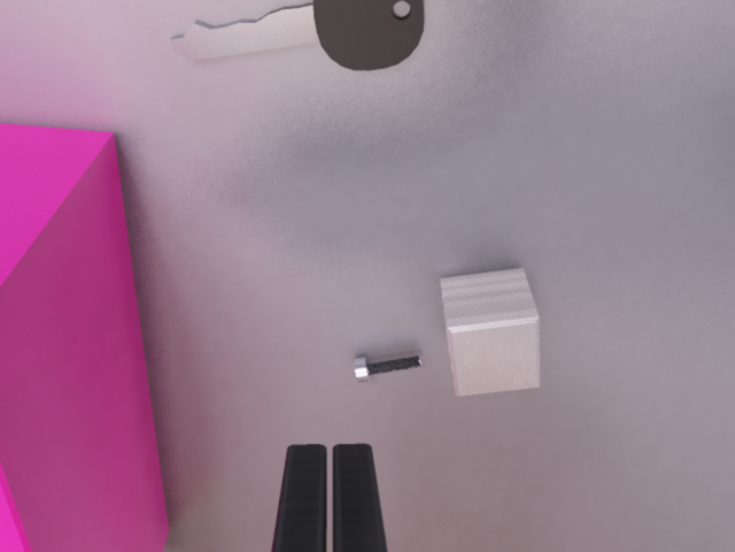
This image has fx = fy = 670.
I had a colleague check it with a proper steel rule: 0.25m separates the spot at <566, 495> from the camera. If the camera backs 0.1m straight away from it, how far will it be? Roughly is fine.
0.35m
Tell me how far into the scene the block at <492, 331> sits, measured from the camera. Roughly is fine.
about 0.17m
